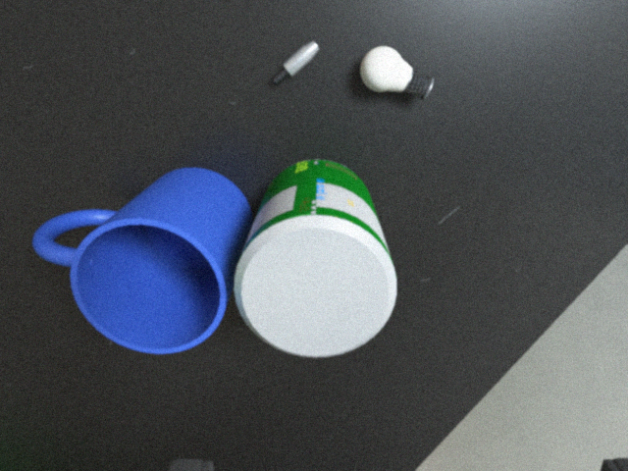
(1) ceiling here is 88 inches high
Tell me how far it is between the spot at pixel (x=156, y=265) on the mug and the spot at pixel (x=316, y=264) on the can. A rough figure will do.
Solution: 6 inches
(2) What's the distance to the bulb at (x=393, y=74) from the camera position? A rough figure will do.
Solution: 10 inches
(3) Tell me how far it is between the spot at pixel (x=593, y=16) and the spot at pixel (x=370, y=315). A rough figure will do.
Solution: 8 inches
